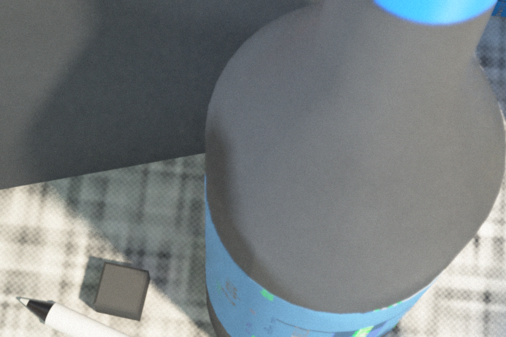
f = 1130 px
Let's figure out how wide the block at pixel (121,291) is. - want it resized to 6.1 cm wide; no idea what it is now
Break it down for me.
Depth ≈ 43.6 cm
Edge pixels: (97, 285), (146, 296)
Size in pixels = sqrt((146 - 97)^2 + (296 - 285)^2) = 50 px
Actual size = depth * size in pixels / focal length = 43.6 * 50 / 1130 = 1.9 cm
